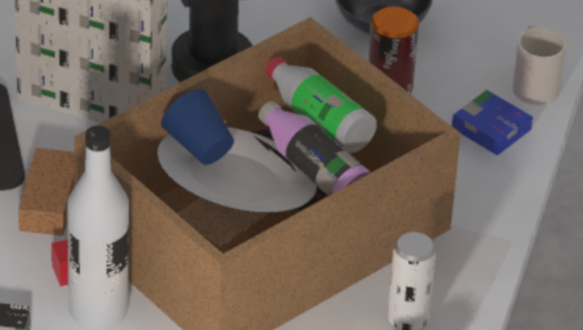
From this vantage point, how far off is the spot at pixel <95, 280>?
Around 3.77 metres

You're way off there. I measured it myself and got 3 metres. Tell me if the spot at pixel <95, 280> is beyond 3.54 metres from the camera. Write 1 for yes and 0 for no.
0

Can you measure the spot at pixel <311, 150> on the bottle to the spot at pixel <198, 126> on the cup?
Around 0.12 metres

